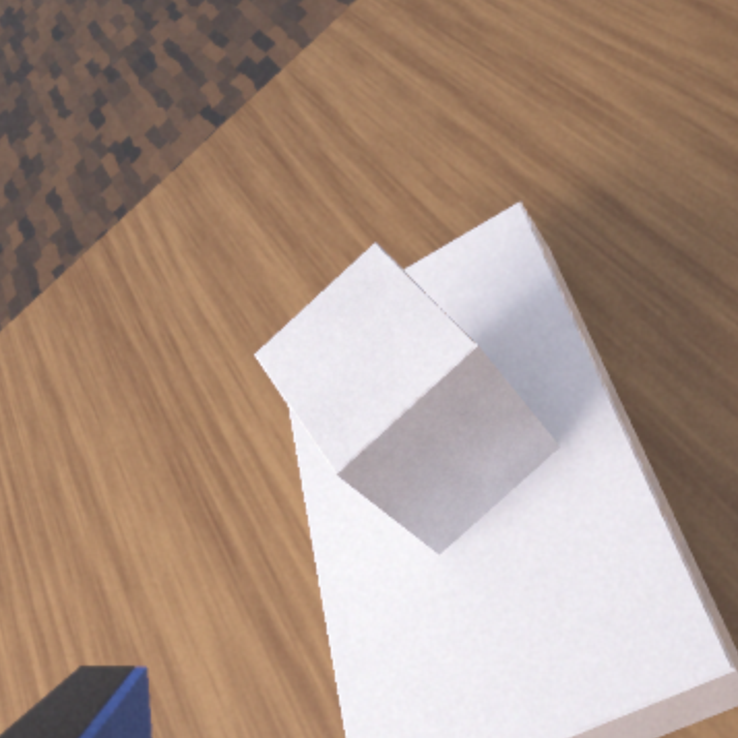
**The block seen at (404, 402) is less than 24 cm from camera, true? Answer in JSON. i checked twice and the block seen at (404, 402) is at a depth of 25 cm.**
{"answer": false}

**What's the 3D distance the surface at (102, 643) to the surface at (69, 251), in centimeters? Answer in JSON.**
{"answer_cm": 228}

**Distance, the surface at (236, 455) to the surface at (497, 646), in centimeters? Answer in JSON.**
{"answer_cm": 19}

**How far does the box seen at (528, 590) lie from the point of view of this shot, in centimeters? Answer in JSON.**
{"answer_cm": 27}

